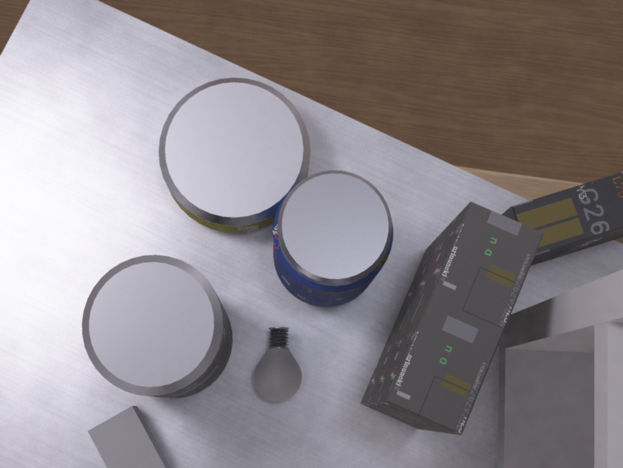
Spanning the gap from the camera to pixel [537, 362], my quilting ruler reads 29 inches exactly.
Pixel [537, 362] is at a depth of 29 inches.
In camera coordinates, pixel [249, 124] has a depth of 28.9 inches.
